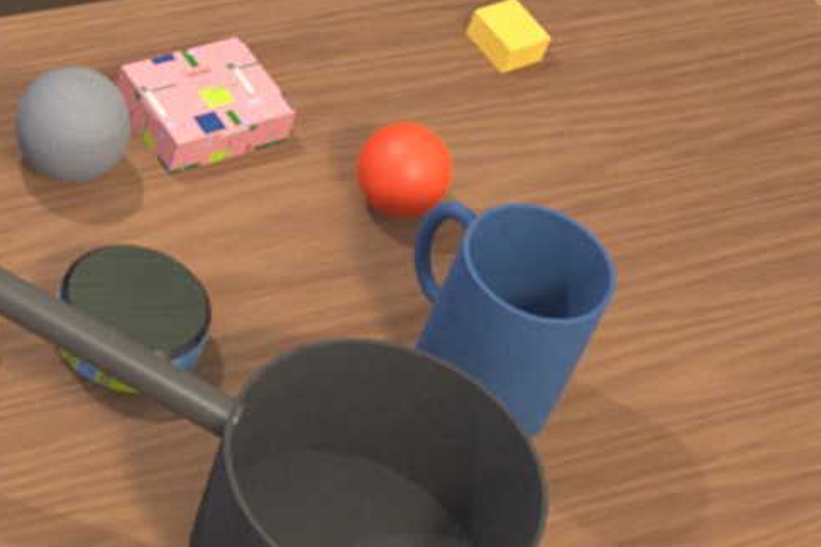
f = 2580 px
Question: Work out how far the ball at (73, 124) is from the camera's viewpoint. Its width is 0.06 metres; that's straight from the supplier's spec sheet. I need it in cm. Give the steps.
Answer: Physical span ≈ 6.0 cm (given)
Endpoints: (16, 125), (129, 125)
Apparent span = 129 - 16 = 113 px
Distance = focal length * physical span / apparent span = 2580 * 6.0 / 113 = 137.0 cm
